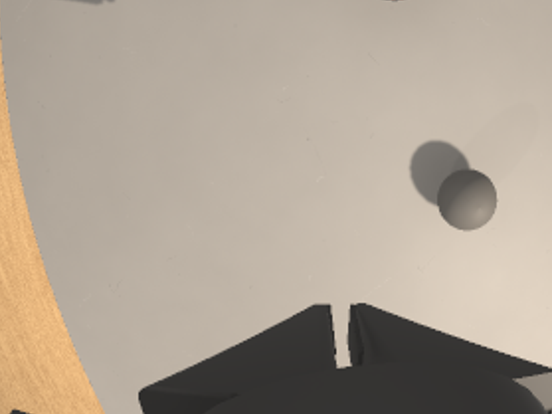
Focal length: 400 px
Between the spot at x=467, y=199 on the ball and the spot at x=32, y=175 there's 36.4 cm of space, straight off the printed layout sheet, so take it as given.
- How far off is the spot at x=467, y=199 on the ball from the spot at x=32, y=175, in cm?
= 36.4
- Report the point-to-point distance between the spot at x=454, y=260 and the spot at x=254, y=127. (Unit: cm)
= 20.4
